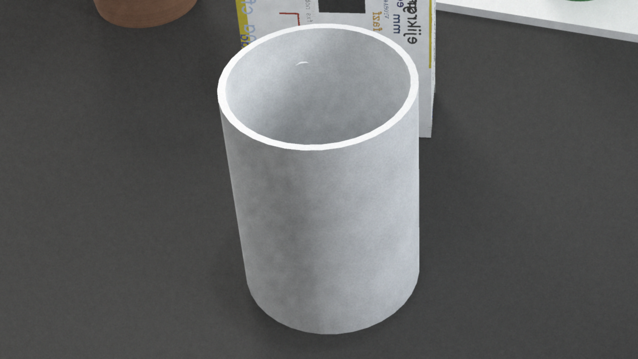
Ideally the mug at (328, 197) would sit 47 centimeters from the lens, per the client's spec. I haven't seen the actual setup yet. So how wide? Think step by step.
Depth ≈ 45.9 cm
Edge pixels: (230, 179), (418, 178)
Span in pixels = sqrt((418 - 230)^2 + (179 - 178)^2) = 188 px
Focal length ≈ 1150 px
Real span = depth * span in pixels / focal length = 45.9 * 188 / 1150 = 7.5 cm
